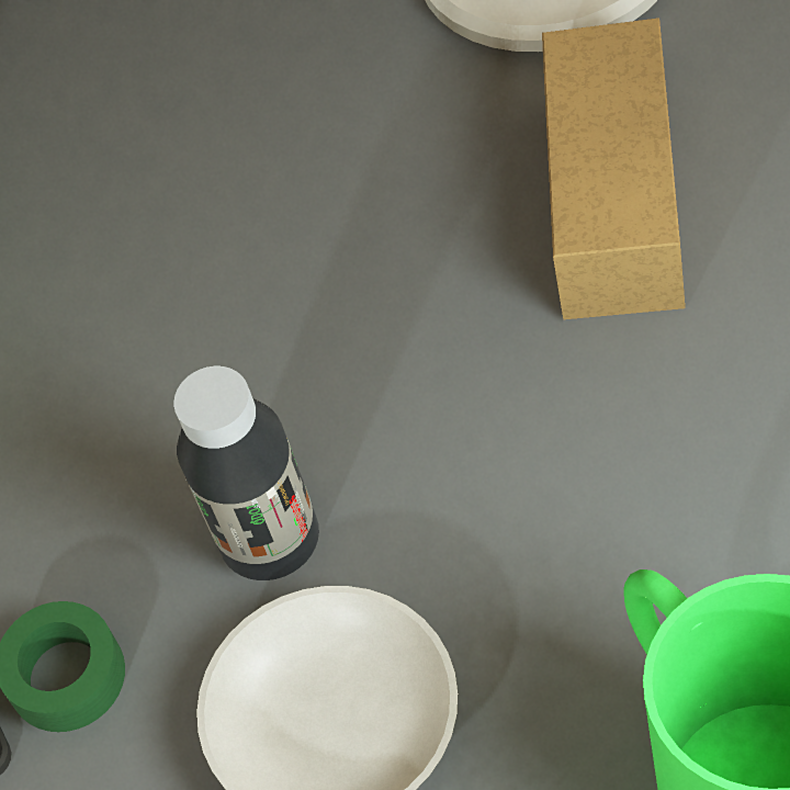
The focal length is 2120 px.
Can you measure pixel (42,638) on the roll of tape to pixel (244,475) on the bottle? Around 5 inches.
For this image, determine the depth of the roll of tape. Around 35.5 inches.
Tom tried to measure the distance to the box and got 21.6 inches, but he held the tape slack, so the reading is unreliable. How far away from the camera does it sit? Around 35.9 inches.
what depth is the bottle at Around 33 inches.
